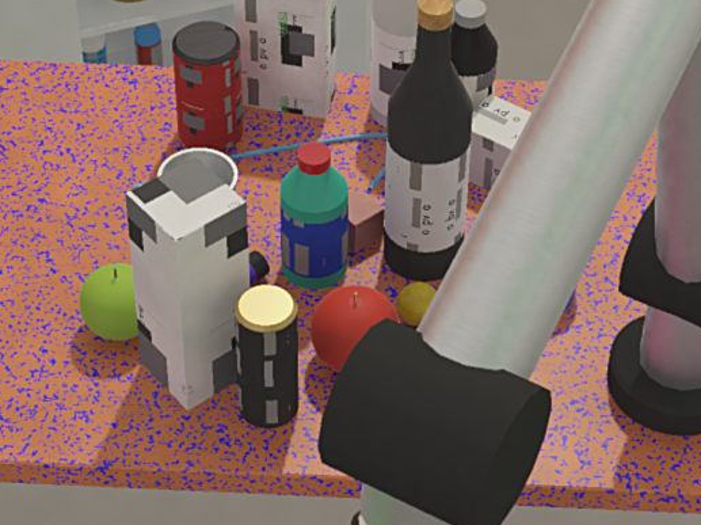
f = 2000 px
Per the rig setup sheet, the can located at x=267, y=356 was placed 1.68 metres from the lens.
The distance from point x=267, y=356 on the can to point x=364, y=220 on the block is 0.25 metres.
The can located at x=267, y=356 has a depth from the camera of 1.68 metres.
